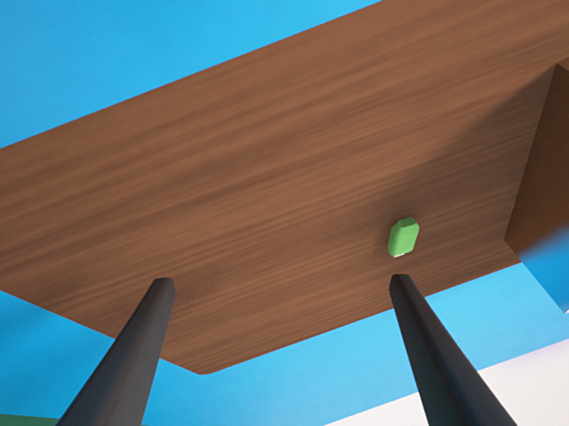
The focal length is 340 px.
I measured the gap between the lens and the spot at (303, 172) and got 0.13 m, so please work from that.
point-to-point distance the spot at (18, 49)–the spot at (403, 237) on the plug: 0.16 m
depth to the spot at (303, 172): 0.13 m
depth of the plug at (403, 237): 0.17 m
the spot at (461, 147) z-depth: 0.14 m
